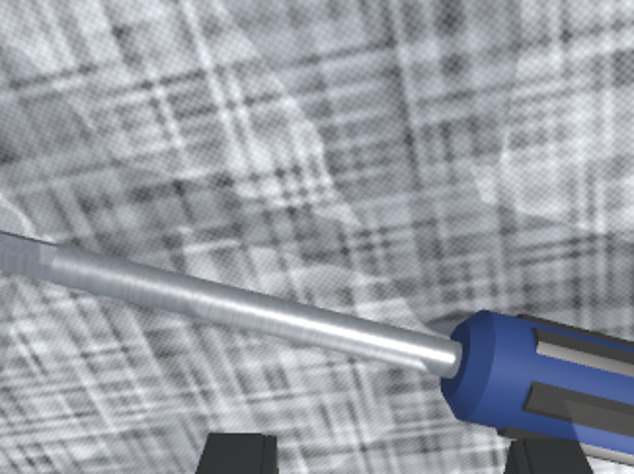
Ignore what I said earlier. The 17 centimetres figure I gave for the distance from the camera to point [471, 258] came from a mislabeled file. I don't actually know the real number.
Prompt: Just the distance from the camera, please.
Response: The camera is 12.9 centimetres from point [471, 258].

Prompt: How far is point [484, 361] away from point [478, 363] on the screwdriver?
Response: Looks like 0.1 centimetres.

